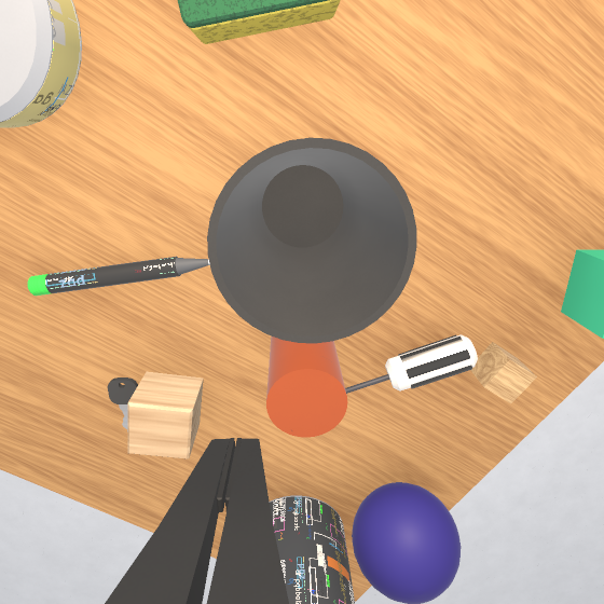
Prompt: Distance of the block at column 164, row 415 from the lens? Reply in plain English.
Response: It's roughly 23.6 cm from the lens.

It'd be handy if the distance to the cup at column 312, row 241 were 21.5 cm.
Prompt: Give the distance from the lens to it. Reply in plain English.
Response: It's roughly 23.4 cm from the lens.

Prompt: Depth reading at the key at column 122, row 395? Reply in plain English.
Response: The camera is 26.7 cm from the key at column 122, row 395.

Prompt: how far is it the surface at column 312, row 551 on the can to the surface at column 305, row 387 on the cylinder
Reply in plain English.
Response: ~13.7 cm

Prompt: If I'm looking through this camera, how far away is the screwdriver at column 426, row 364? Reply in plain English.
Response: 24.8 cm.

